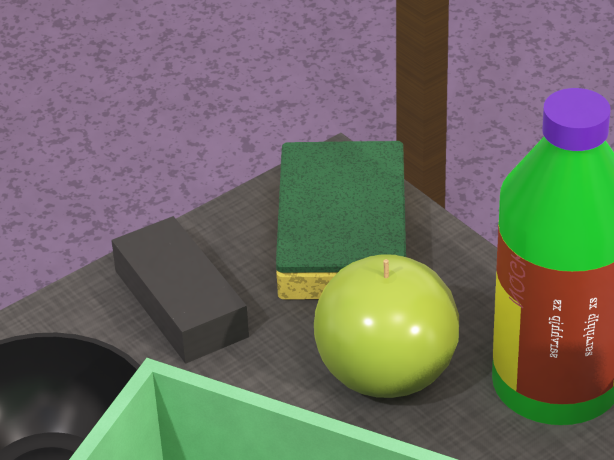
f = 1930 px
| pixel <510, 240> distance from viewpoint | 90 cm |
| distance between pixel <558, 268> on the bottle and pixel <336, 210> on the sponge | 19 cm |
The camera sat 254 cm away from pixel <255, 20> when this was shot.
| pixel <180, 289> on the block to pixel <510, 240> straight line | 19 cm |
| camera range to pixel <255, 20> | 254 cm |
